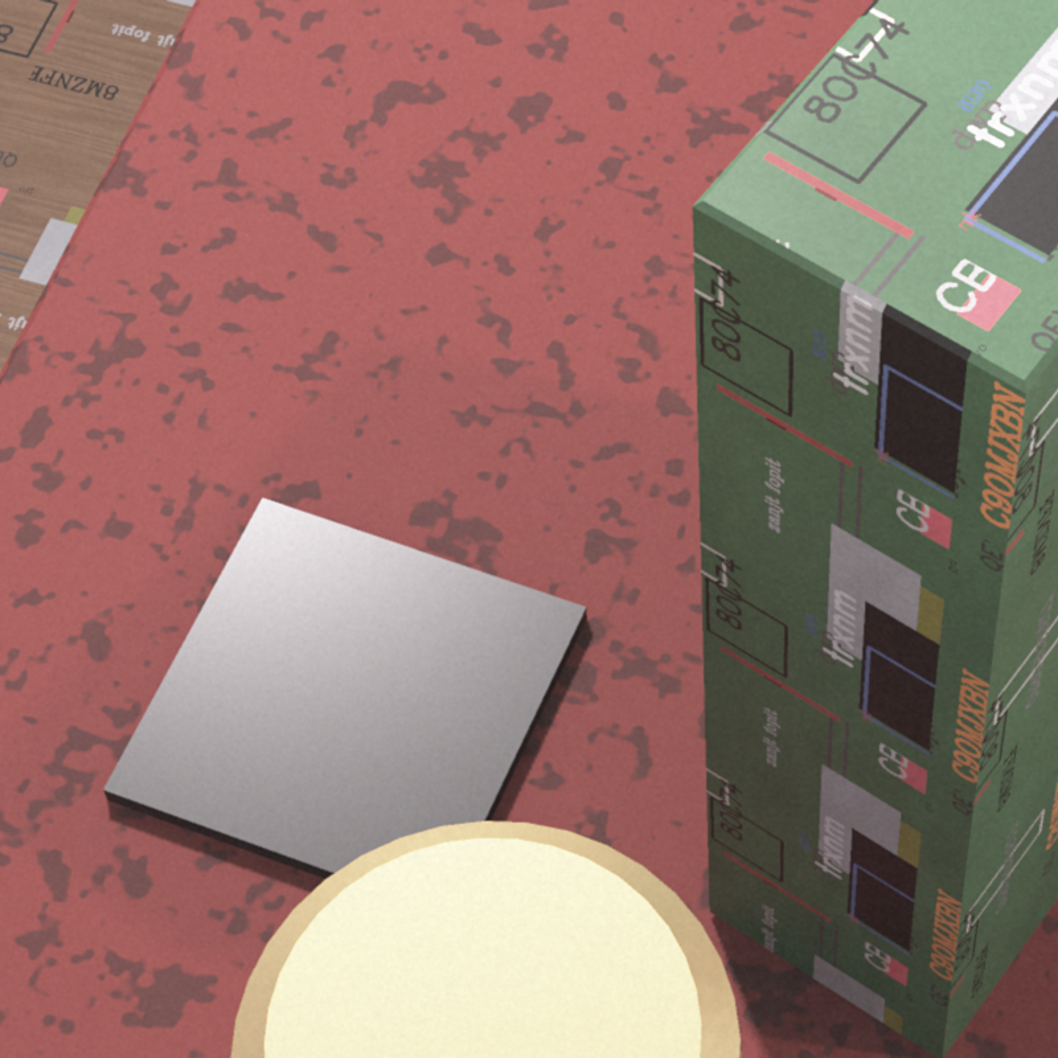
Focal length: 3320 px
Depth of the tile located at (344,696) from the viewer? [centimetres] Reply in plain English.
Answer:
Its depth is about 51 centimeters.
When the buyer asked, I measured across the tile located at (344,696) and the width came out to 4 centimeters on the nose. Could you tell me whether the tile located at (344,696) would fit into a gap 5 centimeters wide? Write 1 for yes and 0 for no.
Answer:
1
